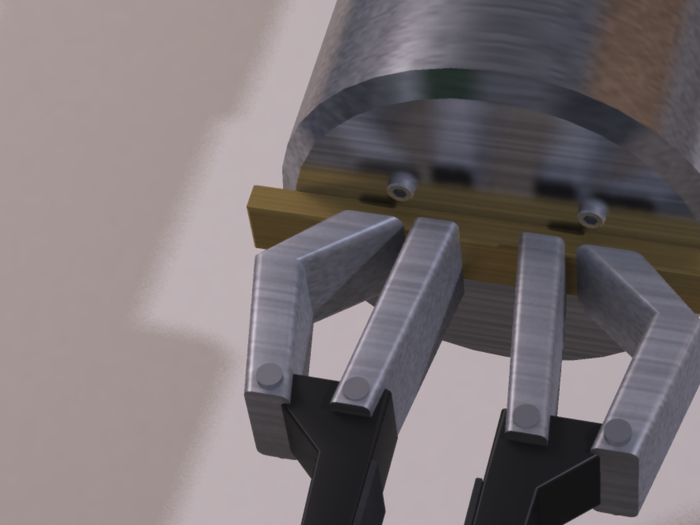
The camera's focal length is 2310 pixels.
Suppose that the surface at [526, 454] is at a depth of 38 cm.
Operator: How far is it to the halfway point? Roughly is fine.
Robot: 19 cm
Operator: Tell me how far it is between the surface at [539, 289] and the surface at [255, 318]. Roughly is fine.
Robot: 5 cm
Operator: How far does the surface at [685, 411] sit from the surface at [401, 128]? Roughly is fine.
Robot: 7 cm
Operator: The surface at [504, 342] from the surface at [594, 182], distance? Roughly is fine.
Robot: 6 cm
